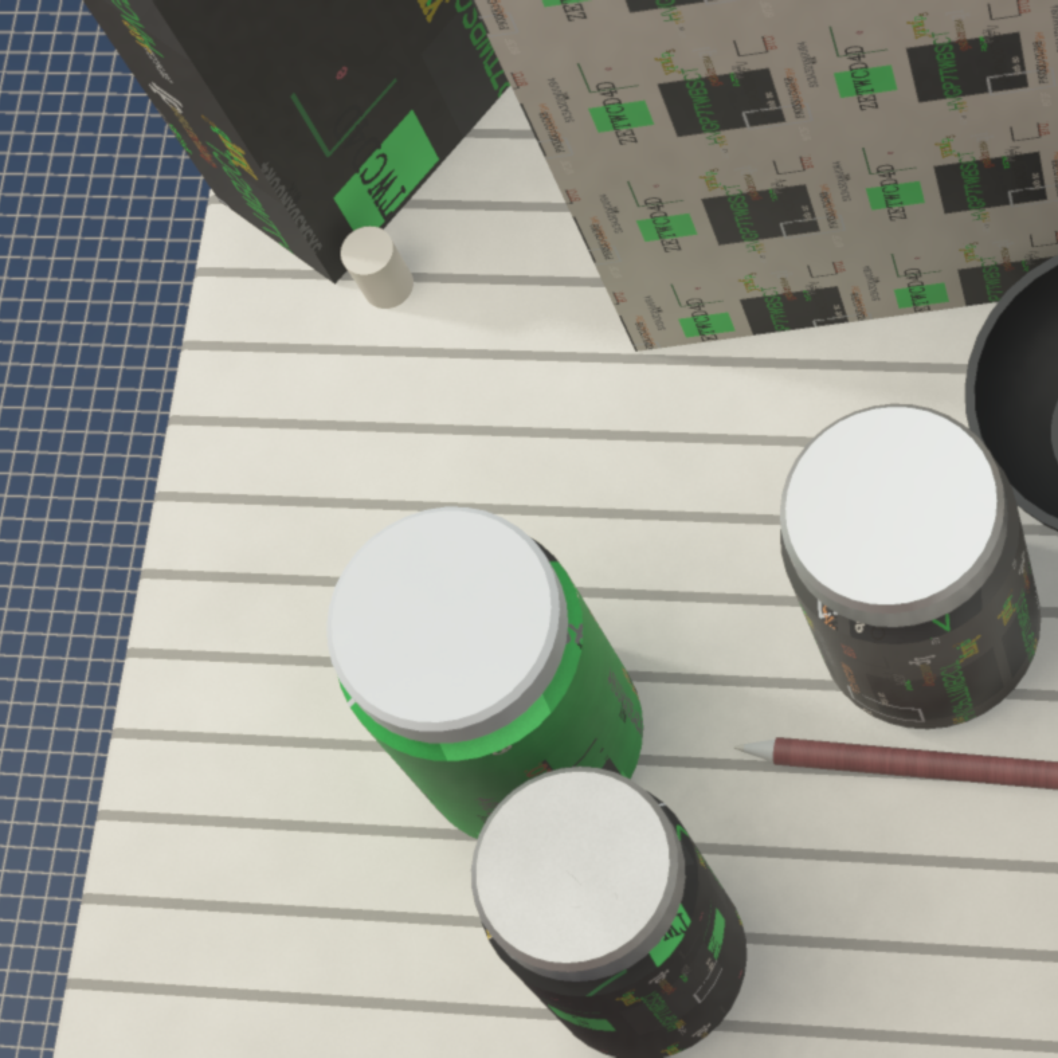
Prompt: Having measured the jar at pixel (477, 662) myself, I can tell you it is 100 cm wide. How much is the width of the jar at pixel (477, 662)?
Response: Roughly 7 cm. The 100 cm figure must have the wrong number or unit.

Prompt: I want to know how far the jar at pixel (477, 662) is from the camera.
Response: about 89.6 cm

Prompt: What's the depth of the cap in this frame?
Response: about 104.8 cm

